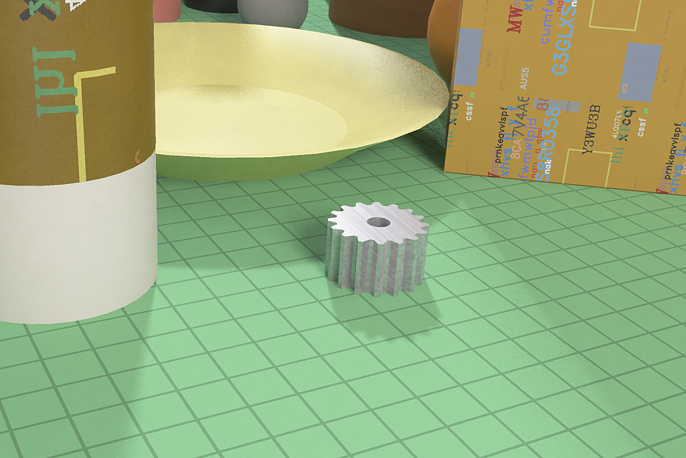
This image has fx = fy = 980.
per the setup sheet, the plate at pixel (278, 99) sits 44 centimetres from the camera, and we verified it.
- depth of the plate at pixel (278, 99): 44 centimetres
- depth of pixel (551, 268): 31 centimetres
